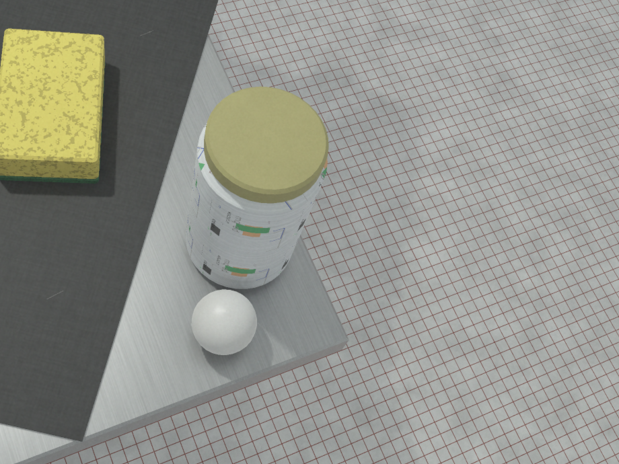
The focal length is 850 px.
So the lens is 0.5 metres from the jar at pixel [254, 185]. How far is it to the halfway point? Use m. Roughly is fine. That would be 0.25 metres.
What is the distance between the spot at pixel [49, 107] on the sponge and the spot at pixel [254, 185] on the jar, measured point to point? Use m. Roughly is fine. It comes to 0.22 metres.
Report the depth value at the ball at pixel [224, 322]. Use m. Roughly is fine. 0.58 metres.
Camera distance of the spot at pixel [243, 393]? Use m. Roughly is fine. That's 1.51 metres.
